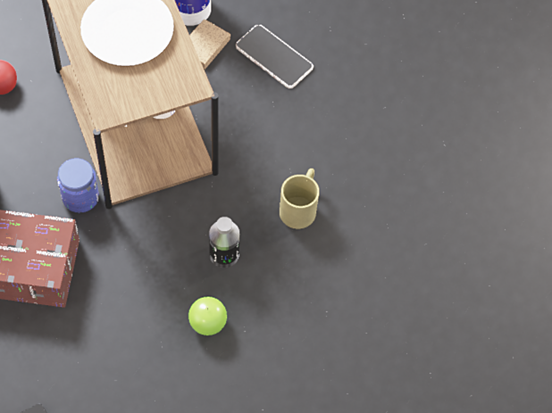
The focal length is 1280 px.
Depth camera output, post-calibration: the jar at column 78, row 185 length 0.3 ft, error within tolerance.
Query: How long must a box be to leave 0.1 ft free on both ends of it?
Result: 0.5 ft.
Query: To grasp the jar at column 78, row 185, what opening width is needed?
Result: 0.2 ft.
